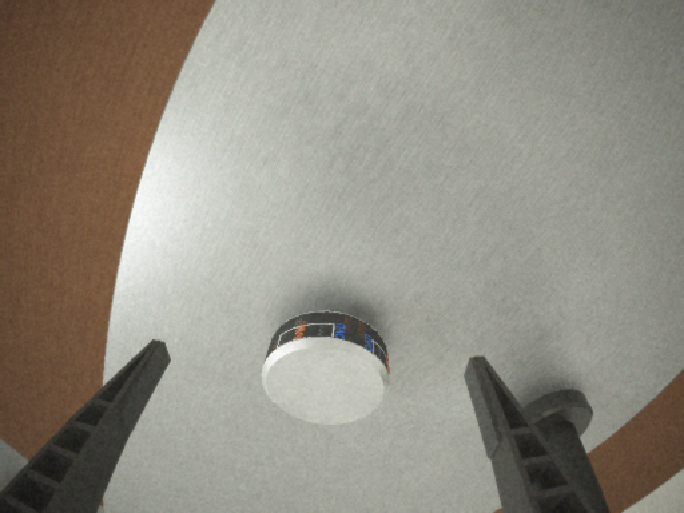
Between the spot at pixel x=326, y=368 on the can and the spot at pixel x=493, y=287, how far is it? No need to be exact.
12 cm
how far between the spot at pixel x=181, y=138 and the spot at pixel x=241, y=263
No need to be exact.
9 cm
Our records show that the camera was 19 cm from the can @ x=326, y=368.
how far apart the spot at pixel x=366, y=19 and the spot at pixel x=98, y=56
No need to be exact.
99 cm
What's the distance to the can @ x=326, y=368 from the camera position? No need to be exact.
19 cm
